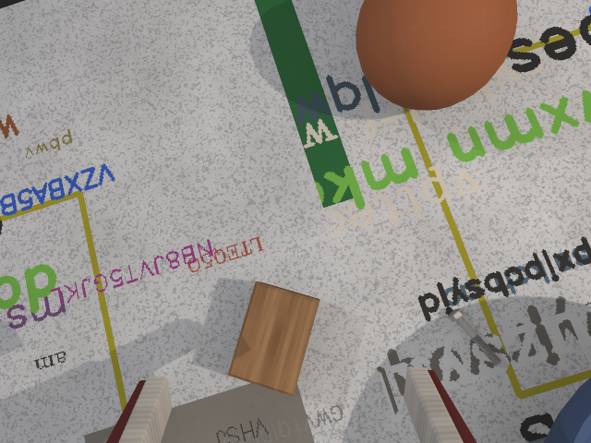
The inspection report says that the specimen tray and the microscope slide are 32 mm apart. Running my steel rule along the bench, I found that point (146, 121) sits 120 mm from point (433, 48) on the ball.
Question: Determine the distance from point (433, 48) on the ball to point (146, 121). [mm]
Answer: 120

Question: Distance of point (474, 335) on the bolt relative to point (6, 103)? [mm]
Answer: 223

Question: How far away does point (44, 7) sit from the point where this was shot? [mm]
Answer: 182

